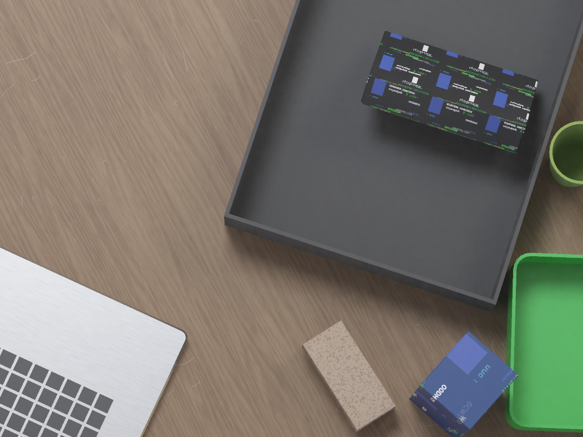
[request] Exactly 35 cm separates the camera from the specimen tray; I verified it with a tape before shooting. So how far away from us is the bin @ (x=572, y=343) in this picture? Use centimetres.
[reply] 306 cm
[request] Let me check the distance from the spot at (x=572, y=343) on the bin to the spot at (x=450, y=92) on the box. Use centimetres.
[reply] 30 cm
